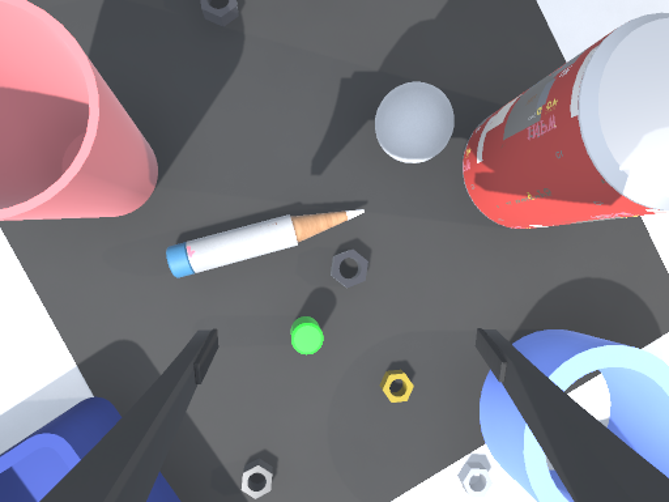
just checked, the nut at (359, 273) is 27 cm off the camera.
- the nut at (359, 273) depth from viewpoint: 27 cm
